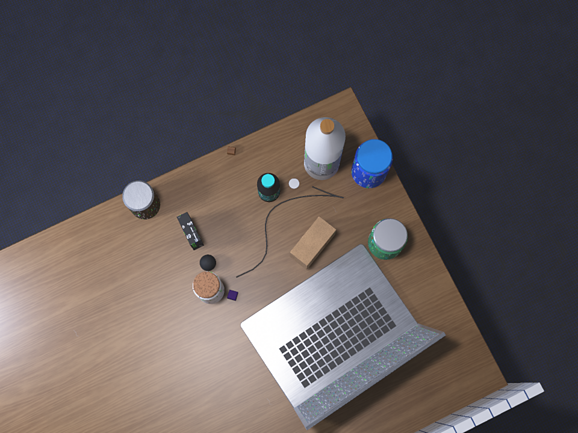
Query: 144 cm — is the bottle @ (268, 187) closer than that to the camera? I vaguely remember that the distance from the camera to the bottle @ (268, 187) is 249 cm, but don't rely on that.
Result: No
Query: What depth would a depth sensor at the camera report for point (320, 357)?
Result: 204 cm
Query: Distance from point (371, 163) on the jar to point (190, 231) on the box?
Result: 45 cm
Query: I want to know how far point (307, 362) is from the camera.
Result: 203 cm
